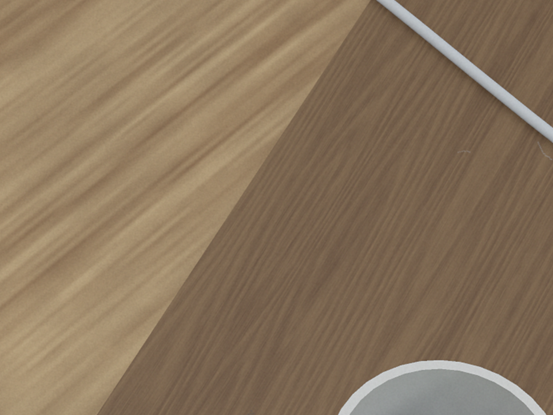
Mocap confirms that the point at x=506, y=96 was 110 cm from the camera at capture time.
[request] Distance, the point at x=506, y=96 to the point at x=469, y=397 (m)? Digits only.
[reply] 0.272
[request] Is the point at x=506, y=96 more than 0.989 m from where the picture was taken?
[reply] yes
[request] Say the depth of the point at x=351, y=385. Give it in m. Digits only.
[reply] 1.005
